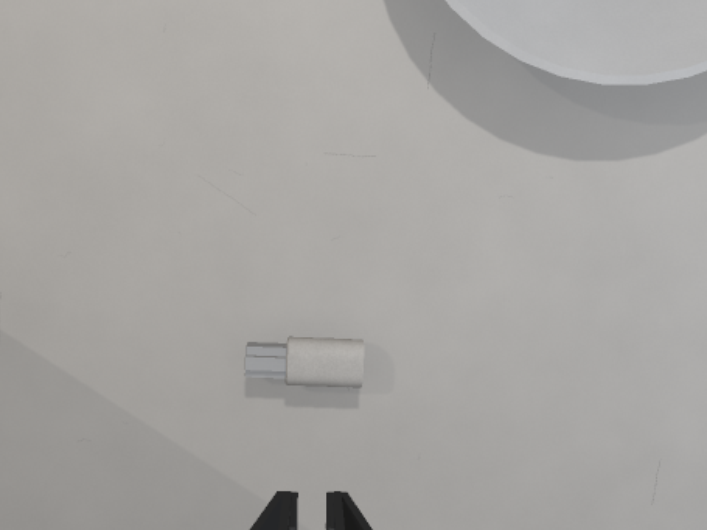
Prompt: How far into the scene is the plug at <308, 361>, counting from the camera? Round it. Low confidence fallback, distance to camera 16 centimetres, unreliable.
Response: Estimated at 22 centimetres.

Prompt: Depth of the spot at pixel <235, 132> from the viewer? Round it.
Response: Somewhere near 22 centimetres.

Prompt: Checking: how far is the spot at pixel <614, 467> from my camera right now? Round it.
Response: Maybe 25 centimetres.

